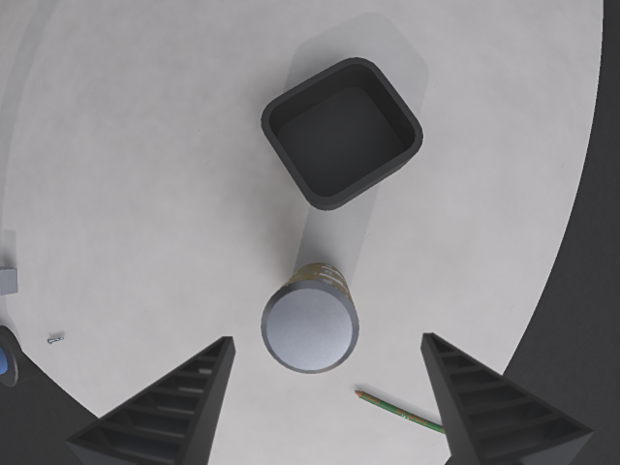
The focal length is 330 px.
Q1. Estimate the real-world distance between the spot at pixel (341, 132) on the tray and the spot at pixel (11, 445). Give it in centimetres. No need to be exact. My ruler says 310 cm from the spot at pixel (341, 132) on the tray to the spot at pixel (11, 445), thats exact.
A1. 310 cm

